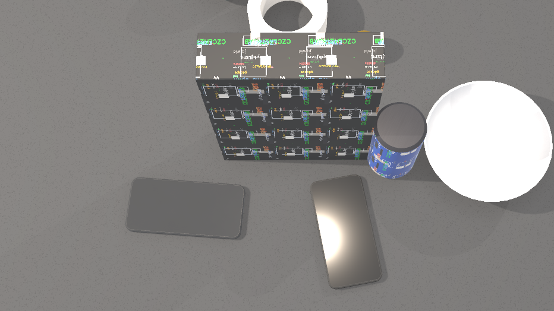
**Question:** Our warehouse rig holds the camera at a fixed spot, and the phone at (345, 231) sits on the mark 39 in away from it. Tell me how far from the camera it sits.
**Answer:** 39 in

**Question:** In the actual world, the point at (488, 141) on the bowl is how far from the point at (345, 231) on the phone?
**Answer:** Around 9.2 in

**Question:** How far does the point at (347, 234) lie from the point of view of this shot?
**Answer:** Around 38.9 in

